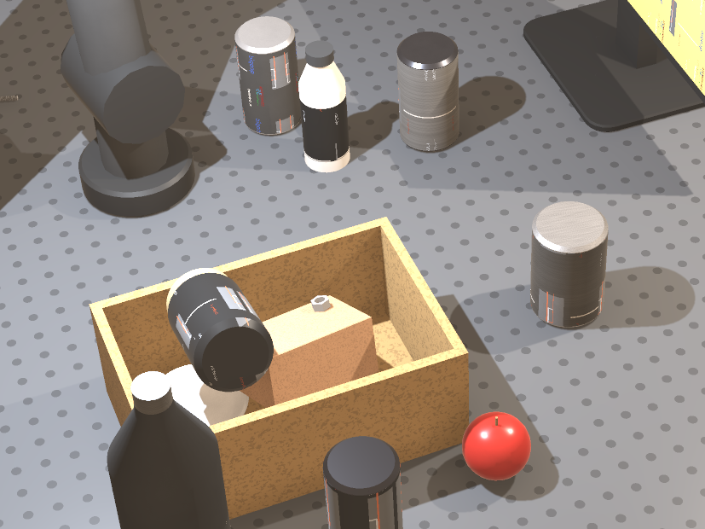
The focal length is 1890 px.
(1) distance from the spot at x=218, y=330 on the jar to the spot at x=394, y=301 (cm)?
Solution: around 26 centimetres
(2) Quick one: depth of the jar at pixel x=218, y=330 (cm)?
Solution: around 165 centimetres
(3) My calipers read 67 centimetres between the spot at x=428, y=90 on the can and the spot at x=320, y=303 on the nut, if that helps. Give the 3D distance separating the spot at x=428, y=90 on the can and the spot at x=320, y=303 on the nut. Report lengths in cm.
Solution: 67 centimetres
